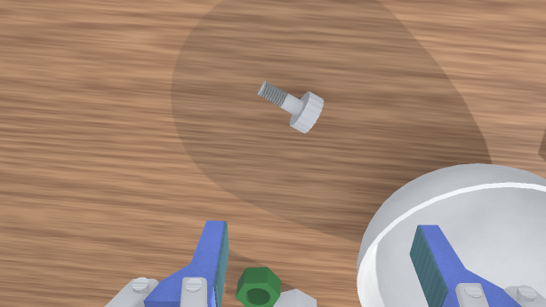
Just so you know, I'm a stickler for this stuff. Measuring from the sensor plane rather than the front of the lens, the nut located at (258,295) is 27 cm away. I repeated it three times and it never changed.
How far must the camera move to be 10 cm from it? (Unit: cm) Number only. 17
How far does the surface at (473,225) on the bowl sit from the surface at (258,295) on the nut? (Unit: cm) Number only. 14.3
